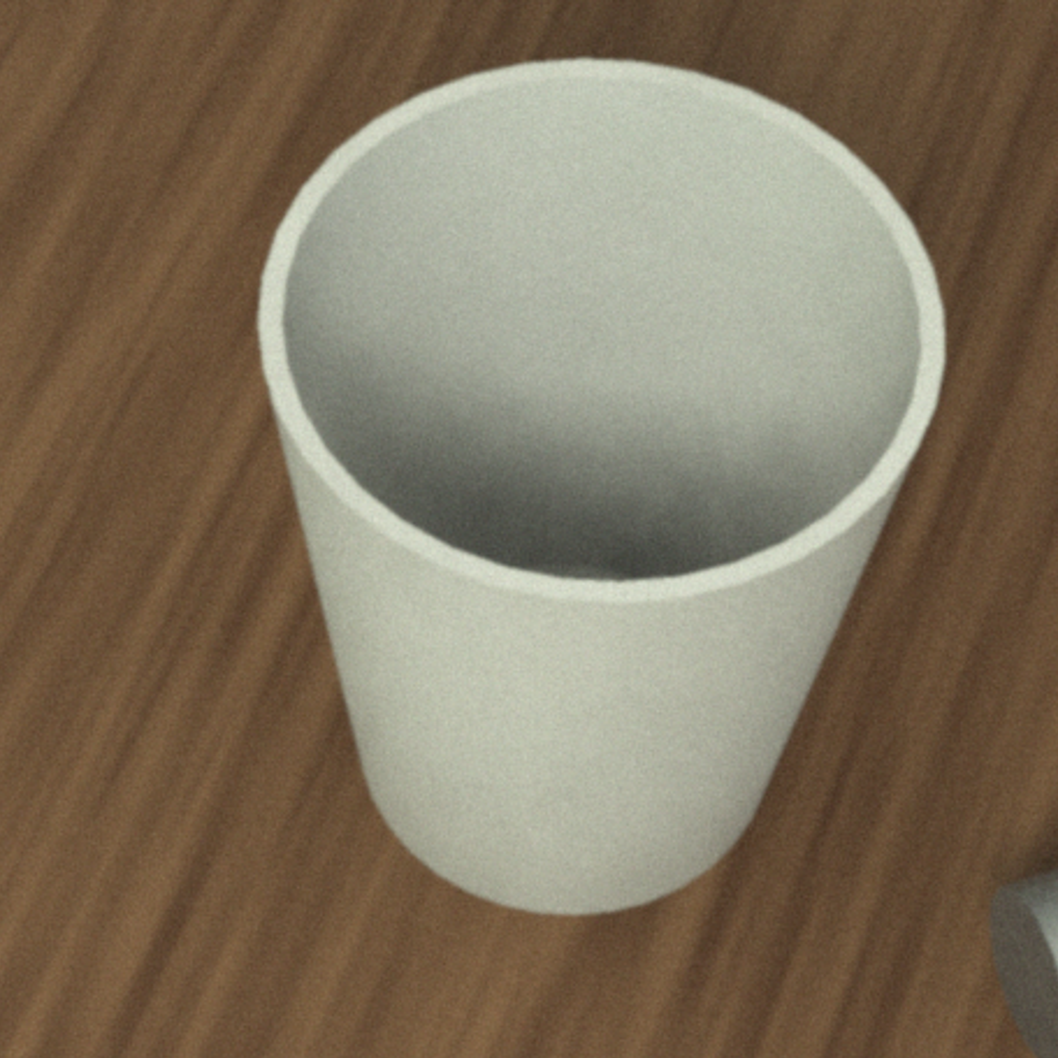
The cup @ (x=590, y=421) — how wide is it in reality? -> 0.083 m.
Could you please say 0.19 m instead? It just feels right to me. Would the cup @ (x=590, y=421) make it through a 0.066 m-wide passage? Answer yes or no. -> No.
